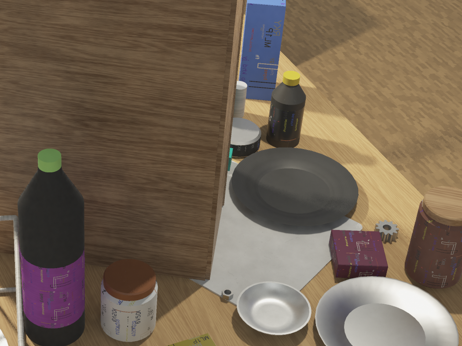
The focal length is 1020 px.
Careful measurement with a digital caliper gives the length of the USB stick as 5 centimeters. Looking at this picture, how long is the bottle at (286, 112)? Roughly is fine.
14 centimeters end to end.
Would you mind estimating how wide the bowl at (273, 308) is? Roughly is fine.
Around 11 centimeters across.
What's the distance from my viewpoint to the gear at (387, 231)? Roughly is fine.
Depth: 167 centimeters.
